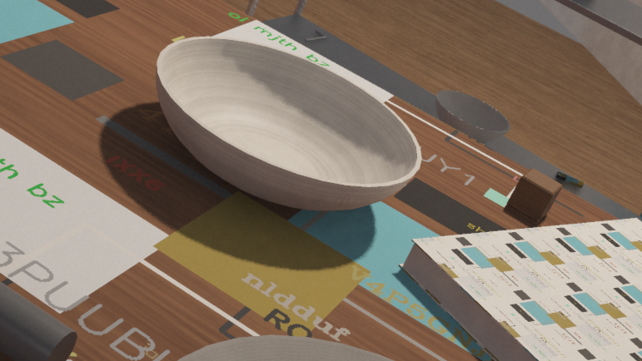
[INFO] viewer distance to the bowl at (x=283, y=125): 31 in
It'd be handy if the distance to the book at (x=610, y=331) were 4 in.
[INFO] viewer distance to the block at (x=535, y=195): 33 in
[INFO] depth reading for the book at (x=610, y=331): 27 in
